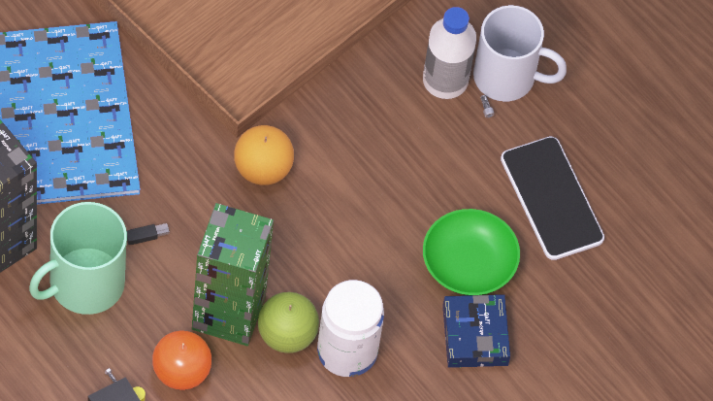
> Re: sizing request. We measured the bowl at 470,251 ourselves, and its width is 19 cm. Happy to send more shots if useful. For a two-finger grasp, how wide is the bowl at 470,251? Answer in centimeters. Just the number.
19
